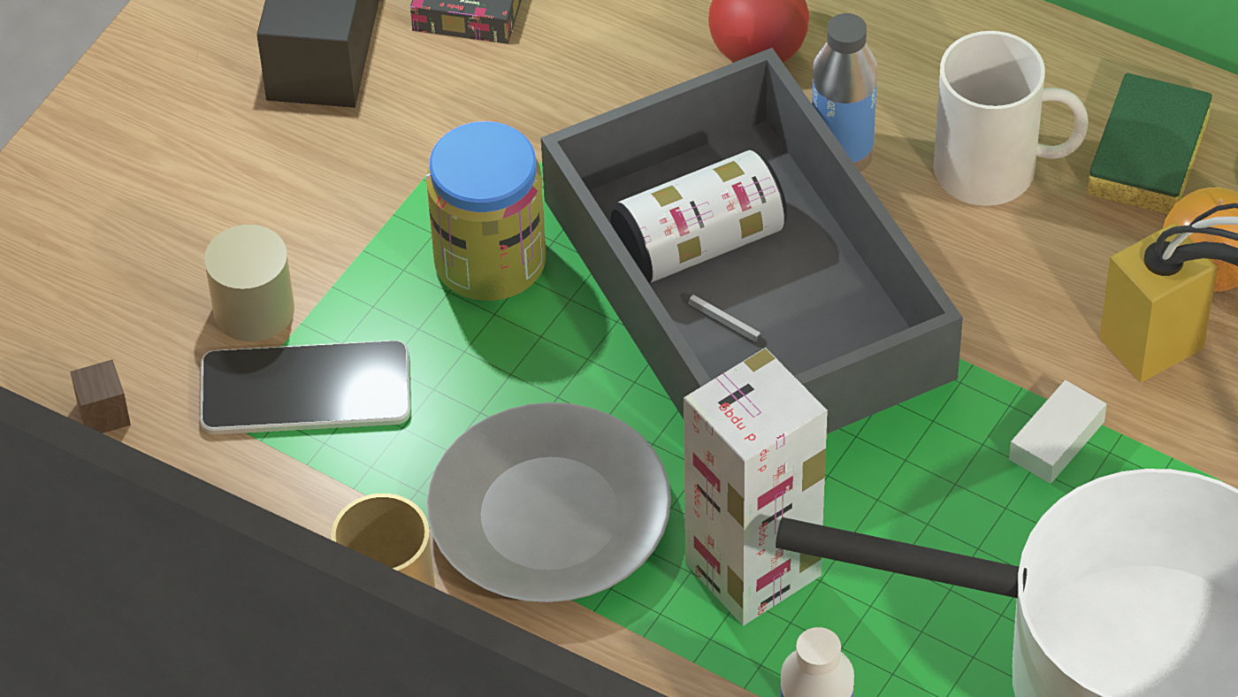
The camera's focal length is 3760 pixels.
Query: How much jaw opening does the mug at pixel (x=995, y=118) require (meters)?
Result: 0.1 m
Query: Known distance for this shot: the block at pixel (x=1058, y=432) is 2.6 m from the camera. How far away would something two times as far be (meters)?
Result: 5.2 m
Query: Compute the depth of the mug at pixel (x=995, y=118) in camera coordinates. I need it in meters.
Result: 2.7 m
